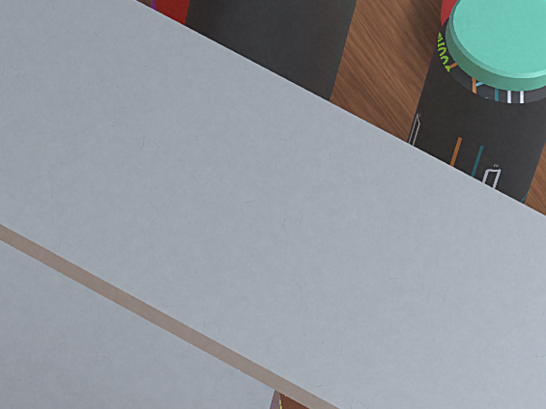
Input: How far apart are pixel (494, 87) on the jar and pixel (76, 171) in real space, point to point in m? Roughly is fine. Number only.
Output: 0.4
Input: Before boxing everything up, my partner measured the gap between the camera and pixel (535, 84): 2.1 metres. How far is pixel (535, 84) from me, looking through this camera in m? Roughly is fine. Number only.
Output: 2.1
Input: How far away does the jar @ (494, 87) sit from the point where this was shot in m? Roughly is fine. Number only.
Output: 2.1
